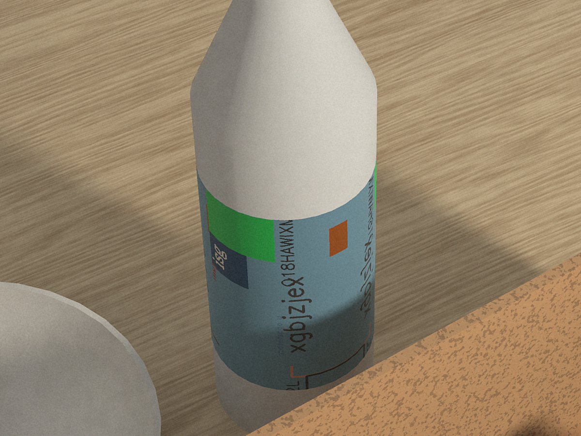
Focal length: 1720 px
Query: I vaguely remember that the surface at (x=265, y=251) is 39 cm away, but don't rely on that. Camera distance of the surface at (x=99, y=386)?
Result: 80.5 cm
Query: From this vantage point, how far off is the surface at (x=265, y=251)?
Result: 71.3 cm
